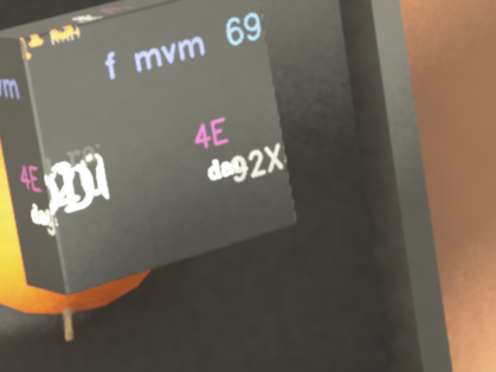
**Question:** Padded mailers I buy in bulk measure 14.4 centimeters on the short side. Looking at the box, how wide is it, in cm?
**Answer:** 8.7

